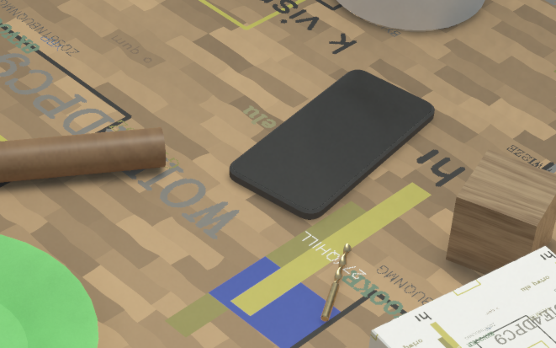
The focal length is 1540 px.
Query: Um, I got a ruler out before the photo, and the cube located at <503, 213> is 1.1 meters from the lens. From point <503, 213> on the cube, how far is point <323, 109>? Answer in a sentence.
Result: Measured in 3D, the distance from point <503, 213> on the cube to point <323, 109> is 0.222 meters.
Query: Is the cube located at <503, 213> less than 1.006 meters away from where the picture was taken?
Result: no
